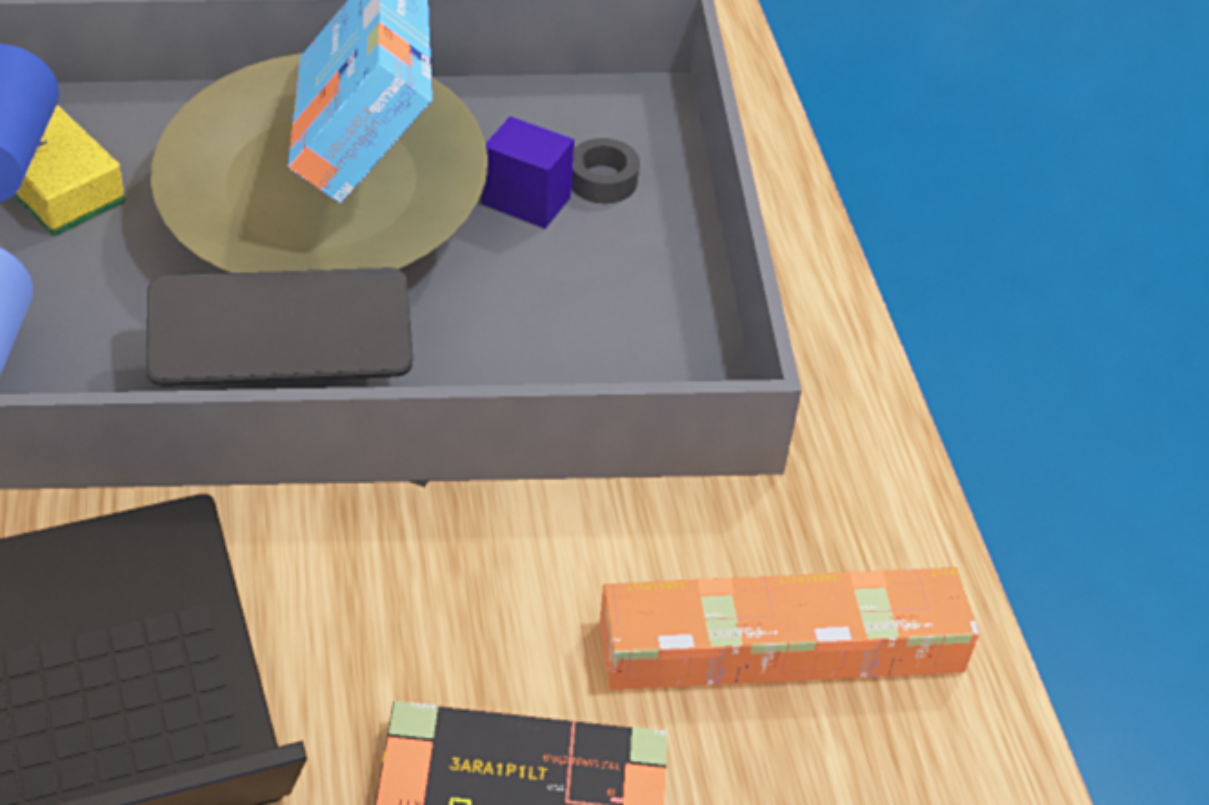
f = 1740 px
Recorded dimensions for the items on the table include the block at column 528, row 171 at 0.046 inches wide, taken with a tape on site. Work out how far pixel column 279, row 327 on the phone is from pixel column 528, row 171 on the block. Close to 8.5 inches.
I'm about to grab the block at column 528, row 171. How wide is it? I think there's been a mix-up: it looks like 2.4 inches, not 0.046 inches.
